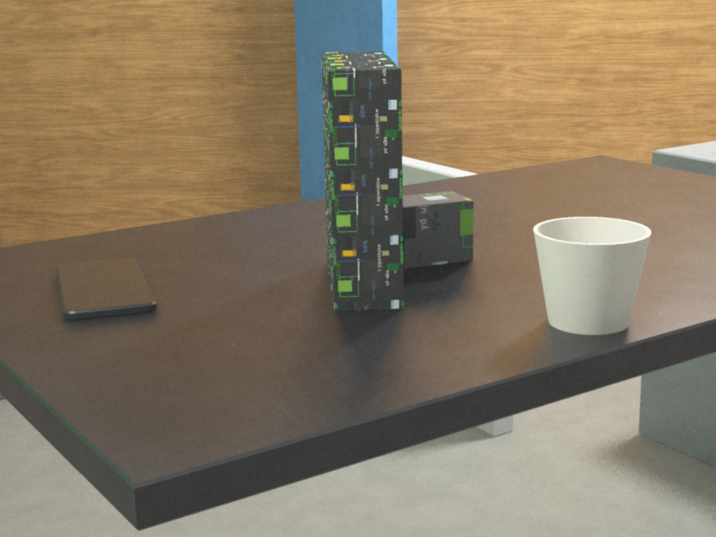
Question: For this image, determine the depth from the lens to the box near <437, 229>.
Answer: That's 1085 mm.

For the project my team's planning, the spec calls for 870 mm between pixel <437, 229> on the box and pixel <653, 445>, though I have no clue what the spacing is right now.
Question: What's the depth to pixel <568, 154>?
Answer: Looks like 3935 mm.

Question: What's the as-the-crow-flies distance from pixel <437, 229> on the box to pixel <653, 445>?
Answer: approx 1678 mm

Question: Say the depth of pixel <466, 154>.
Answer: It's 3940 mm away.

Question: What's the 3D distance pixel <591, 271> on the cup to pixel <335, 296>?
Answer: roughly 217 mm

